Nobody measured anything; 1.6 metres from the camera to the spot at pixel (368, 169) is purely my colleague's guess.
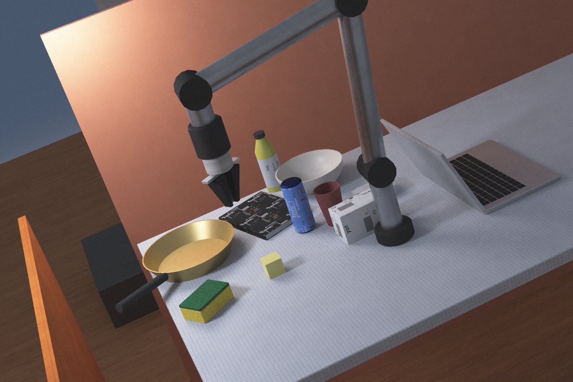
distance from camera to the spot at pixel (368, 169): 2 metres
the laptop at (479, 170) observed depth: 2.2 metres
